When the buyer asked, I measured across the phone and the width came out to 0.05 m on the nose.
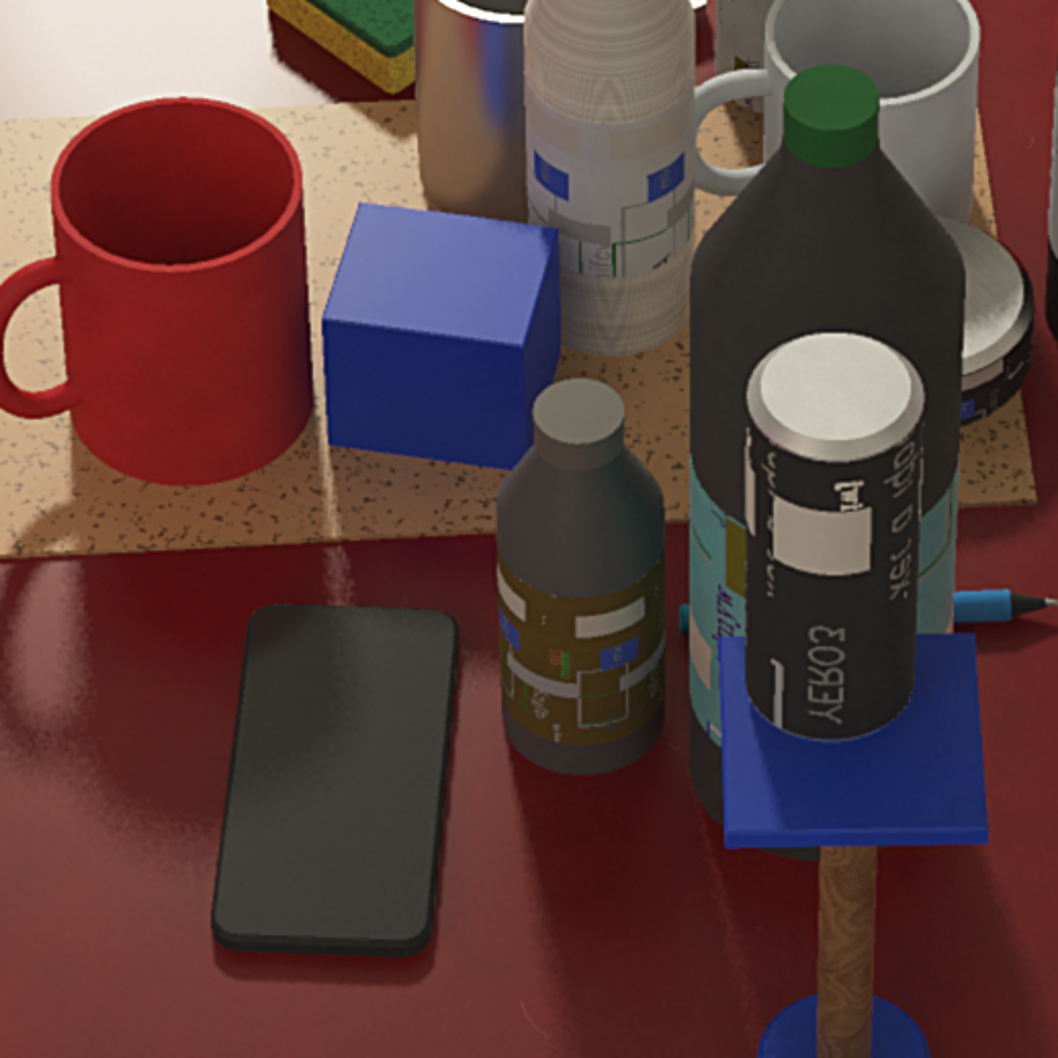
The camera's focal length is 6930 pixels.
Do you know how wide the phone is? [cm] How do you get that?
True size ≈ 5.0 cm (given)
No estimate is needed, so the answer is 5.0 cm.
